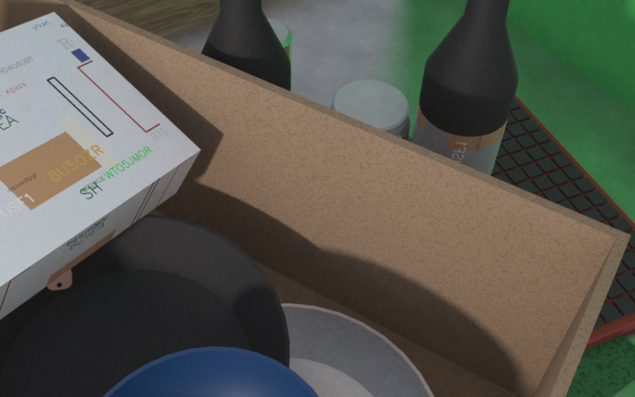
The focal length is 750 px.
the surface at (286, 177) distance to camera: 596 mm
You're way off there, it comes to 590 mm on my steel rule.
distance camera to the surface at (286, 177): 590 mm
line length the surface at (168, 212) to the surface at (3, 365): 221 mm
